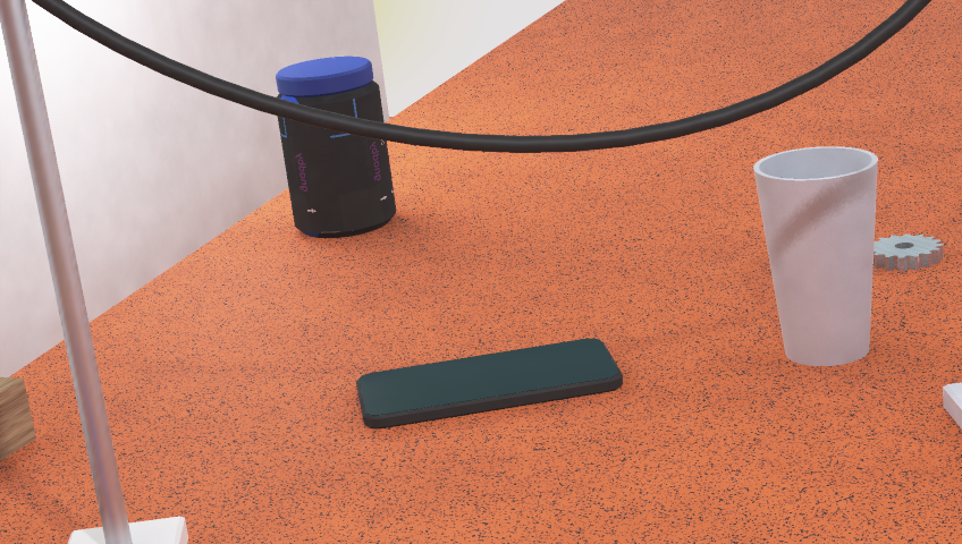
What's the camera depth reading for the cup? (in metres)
Around 0.981 m.
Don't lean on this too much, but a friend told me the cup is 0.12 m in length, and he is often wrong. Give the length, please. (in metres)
Around 0.124 m long.
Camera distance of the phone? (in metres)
Roughly 1.023 m.
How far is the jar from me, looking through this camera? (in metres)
Looks like 1.339 m.
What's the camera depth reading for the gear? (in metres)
1.149 m, roughly.
